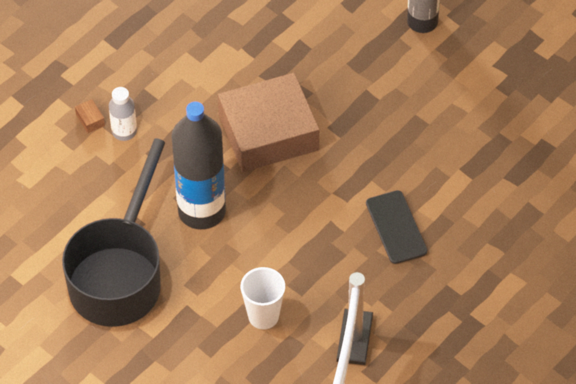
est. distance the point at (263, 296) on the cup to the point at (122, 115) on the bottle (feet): 1.5
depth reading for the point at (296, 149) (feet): 13.6
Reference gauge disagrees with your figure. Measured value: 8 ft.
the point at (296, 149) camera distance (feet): 8
